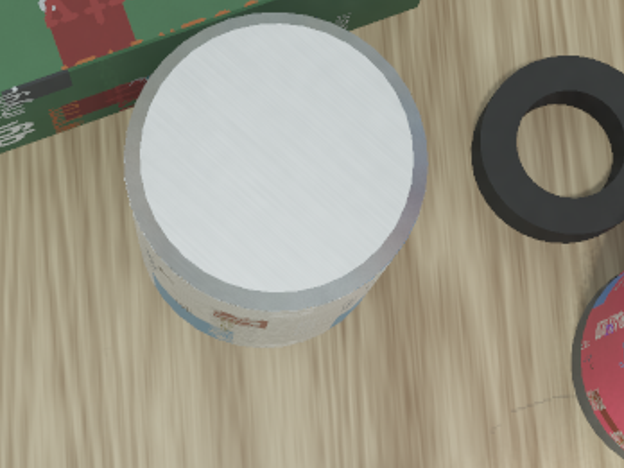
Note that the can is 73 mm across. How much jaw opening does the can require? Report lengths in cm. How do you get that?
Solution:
Actual span = 7.3 cm, as given
There's nothing to calculate: the width is 7.3 cm.
